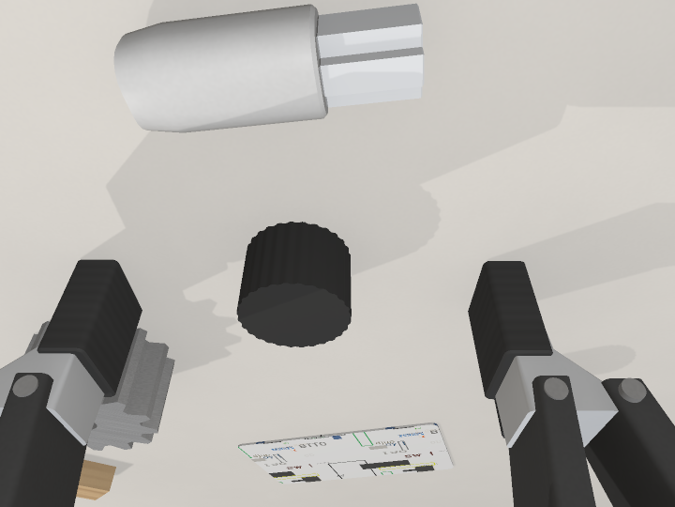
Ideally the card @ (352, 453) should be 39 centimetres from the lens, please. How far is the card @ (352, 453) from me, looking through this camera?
22.2 centimetres
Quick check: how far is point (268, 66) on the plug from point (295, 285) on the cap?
4.6 centimetres
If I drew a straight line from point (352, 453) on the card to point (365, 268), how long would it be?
12.7 centimetres
